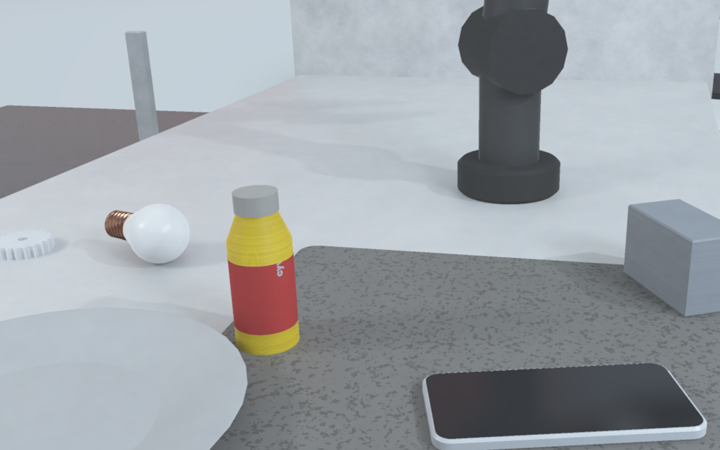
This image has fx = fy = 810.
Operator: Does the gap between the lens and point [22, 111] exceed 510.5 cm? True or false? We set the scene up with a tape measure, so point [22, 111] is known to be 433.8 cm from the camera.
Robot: false
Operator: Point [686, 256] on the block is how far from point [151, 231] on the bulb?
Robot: 30.4 cm
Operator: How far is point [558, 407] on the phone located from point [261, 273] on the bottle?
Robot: 14.6 cm
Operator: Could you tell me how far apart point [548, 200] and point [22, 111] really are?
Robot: 424.9 cm
